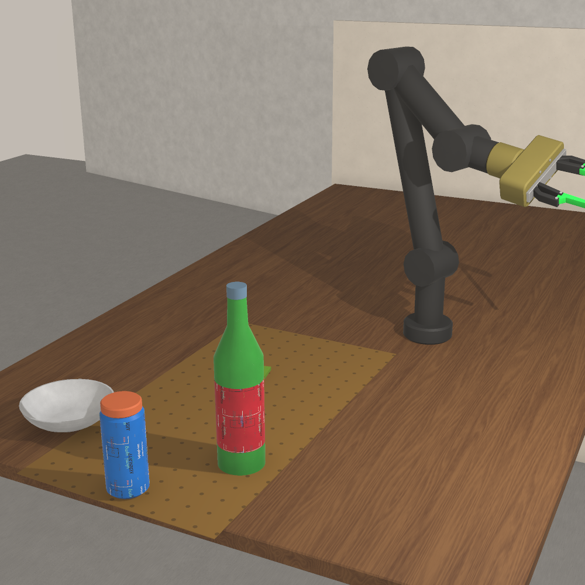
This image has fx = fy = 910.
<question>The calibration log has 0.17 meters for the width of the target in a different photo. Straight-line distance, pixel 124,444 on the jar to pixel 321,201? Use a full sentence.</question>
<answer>From pixel 124,444 on the jar to pixel 321,201 it is 1.7 meters.</answer>
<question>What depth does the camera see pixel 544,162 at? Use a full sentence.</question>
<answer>Relative to the camera, pixel 544,162 sits at a depth of 1.59 meters.</answer>
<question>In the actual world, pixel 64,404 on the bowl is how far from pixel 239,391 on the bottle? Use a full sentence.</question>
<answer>Taking depth into account, pixel 64,404 on the bowl and pixel 239,391 on the bottle are 0.42 meters apart.</answer>
